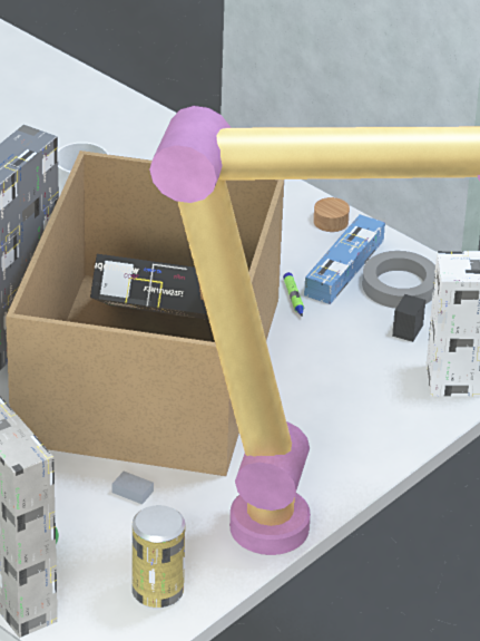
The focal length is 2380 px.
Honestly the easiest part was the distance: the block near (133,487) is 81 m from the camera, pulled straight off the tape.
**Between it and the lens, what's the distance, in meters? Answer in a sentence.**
I think there's been a mix-up: it looks like 3.17 m, not 81 m.

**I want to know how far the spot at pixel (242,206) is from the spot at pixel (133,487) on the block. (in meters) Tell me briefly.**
About 0.49 m, straight-line.

